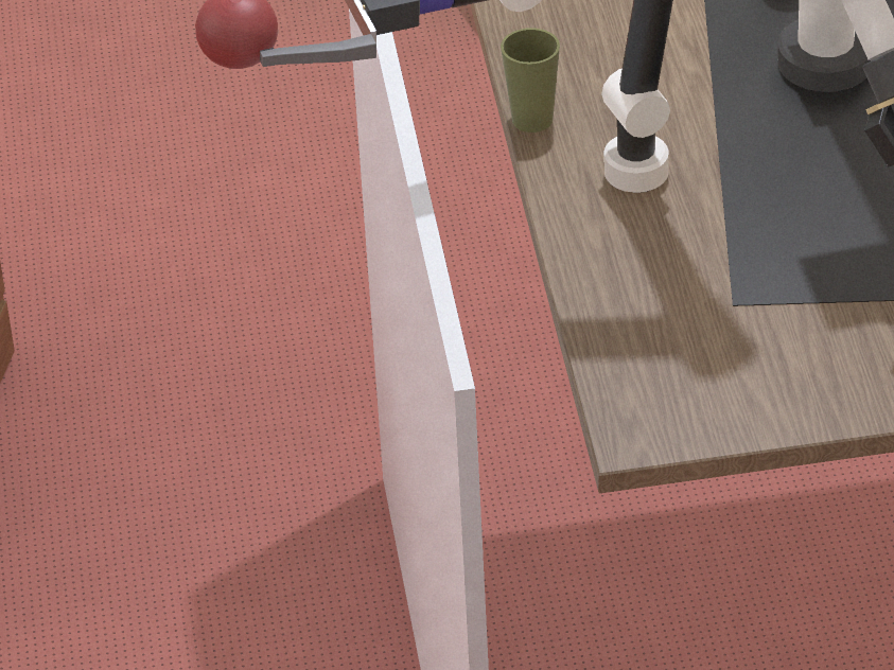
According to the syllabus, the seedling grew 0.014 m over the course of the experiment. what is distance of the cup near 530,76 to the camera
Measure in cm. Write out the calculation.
Actual span ≈ 11.5 cm
Endpoints: (530, 28), (530, 131)
Apparent span = 131 - 28 = 103 px
Focal length ≈ 3590 px
Depth = focal length * actual span / apparent span = 3590 * 11.5 / 103 = 400.8 cm
